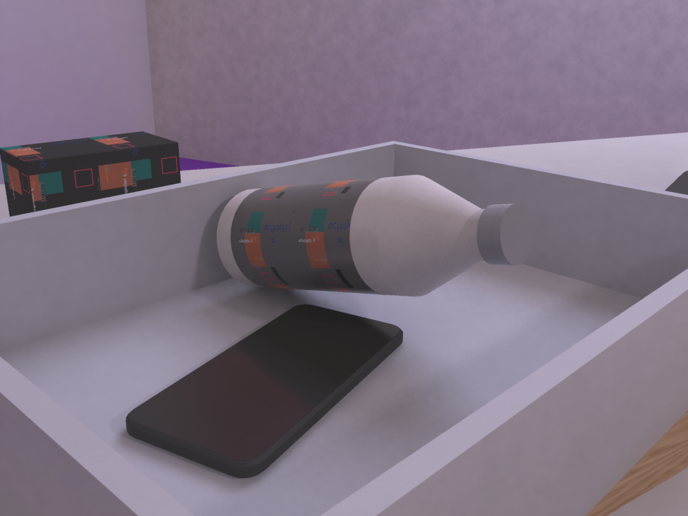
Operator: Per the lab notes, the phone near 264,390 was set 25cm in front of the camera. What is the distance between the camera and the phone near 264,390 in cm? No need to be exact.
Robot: 25cm
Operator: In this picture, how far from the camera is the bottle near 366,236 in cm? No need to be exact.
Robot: Around 27cm
